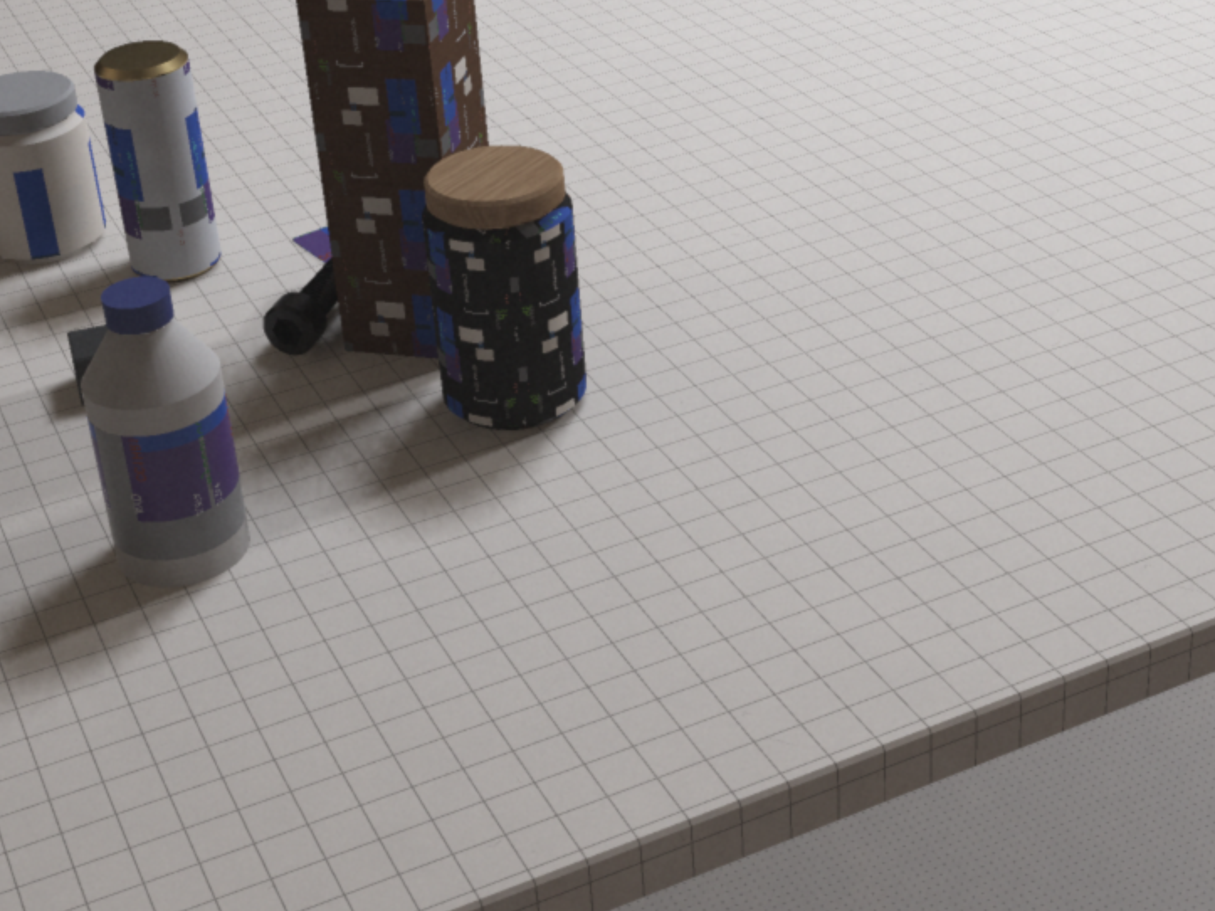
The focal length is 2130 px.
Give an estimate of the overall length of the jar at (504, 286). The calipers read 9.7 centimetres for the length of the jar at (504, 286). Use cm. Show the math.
Actual size = 9.7 cm, as given
No estimate is needed, so the answer is 9.7 cm.
